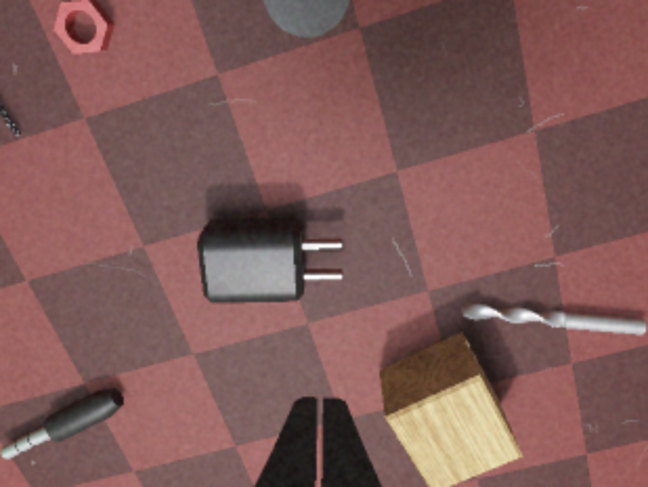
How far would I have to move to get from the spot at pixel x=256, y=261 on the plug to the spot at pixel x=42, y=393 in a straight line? About 131 millimetres
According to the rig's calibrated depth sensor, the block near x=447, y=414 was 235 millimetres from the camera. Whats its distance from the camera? 235 millimetres
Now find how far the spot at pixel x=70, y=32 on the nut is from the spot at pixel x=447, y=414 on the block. About 195 millimetres
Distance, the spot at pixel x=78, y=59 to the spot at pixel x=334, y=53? About 92 millimetres
